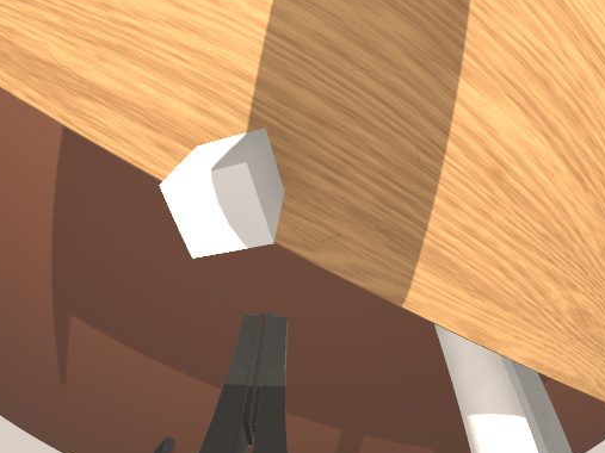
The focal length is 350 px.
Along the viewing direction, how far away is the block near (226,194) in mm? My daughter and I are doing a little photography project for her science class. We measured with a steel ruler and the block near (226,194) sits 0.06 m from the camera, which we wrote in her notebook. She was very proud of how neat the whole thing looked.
60

